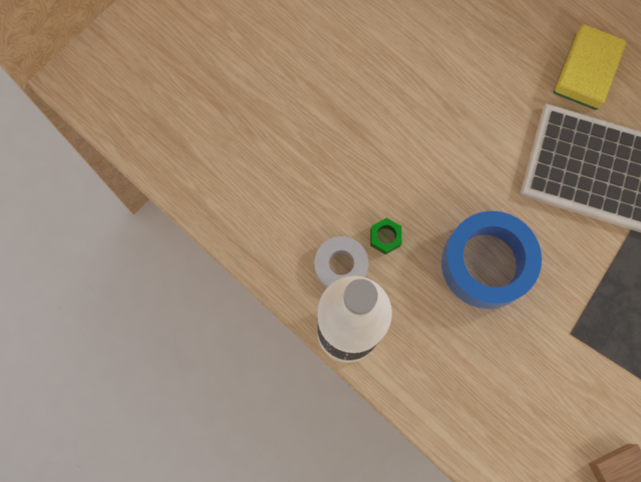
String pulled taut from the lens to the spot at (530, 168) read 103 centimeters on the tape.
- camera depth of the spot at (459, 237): 98 centimeters
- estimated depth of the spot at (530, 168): 103 centimeters
